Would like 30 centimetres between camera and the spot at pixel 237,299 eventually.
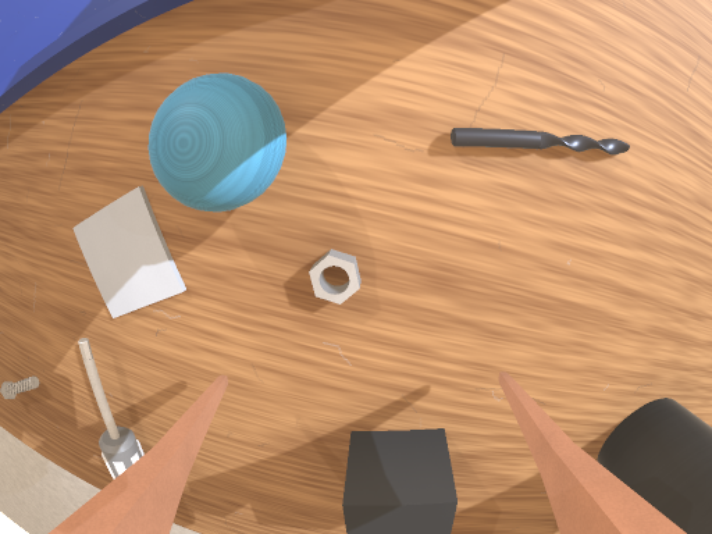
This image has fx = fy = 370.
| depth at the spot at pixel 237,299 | 14 centimetres. |
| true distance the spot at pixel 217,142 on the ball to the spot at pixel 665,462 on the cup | 21 centimetres. |
